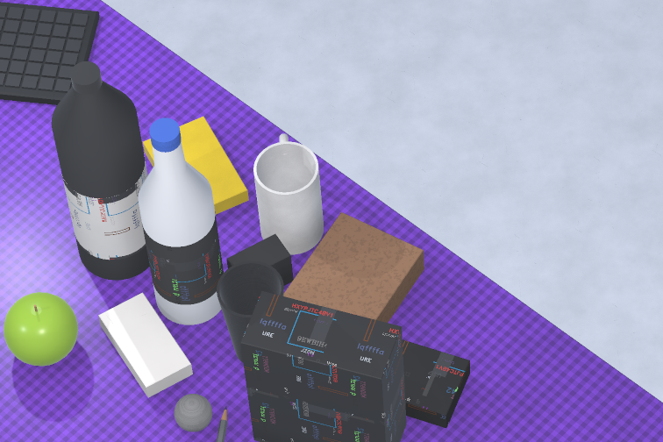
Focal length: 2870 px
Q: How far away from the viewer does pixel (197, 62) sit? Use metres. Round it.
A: That's 4 m.
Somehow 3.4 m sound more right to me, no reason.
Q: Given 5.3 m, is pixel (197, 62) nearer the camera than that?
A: Yes
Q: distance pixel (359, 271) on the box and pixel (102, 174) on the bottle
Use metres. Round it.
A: That's roughly 0.3 m.
